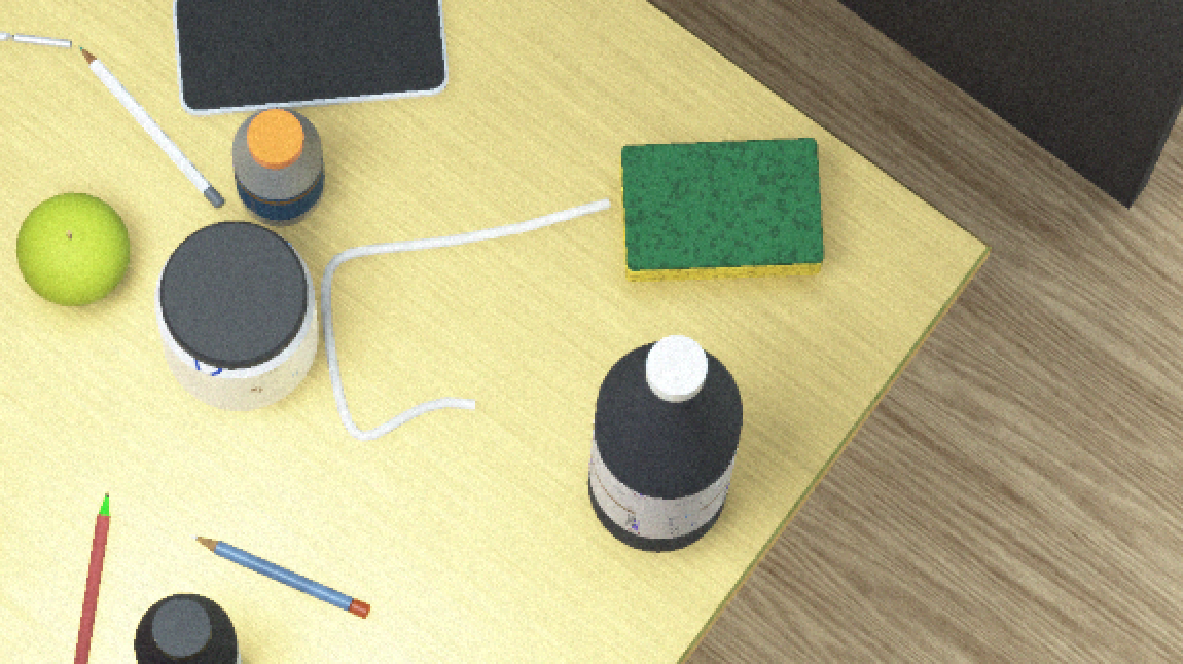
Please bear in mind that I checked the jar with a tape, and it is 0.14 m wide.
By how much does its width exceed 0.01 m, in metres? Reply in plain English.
That comes to 0.13 m.
